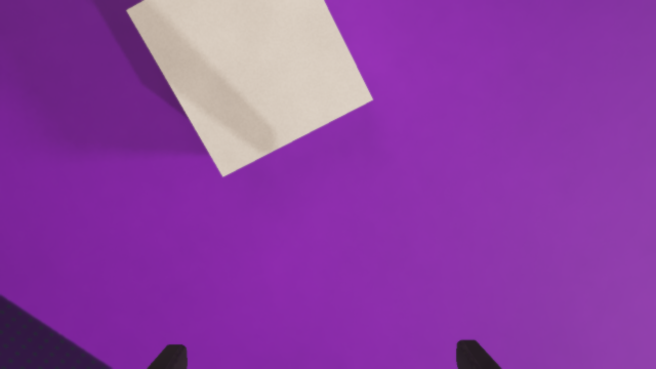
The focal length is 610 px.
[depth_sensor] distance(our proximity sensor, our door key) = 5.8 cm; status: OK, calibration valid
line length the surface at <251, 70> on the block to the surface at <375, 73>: 5.6 cm.
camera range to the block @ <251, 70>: 20.2 cm.
